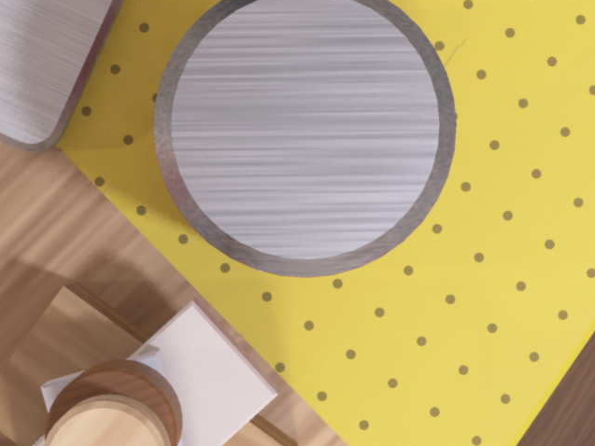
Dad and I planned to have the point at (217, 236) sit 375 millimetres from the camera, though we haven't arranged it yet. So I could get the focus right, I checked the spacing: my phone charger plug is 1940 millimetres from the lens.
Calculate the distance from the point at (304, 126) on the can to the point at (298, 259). 29 millimetres
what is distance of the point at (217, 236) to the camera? 522 millimetres
